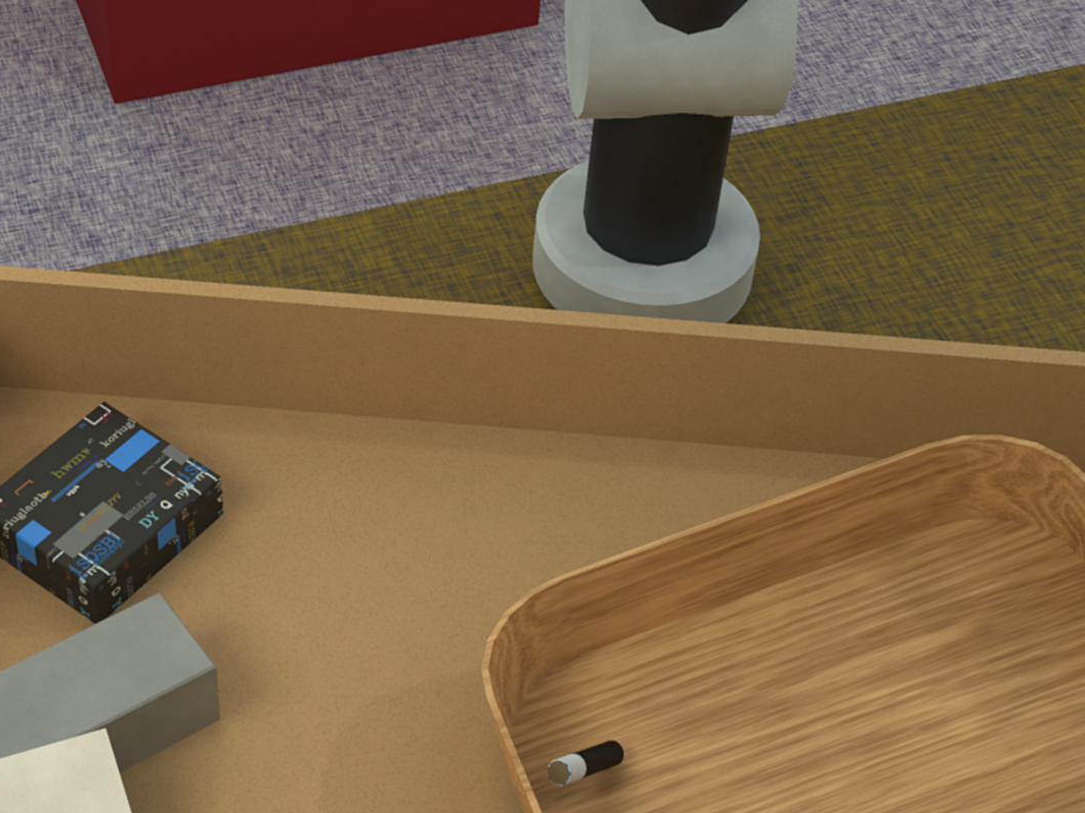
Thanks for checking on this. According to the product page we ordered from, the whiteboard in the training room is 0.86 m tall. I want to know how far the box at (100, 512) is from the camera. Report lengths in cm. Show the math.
True size ≈ 8.7 cm
Opposite edges: (26, 575), (171, 445)
Size in pixels = sqrt((171 - 26)^2 + (575 - 445)^2) = 195 px
Focal length ≈ 2230 px
Distance from the camera = focal length * true size / size in pixels = 2230 * 8.7 / 195 = 99.5 cm
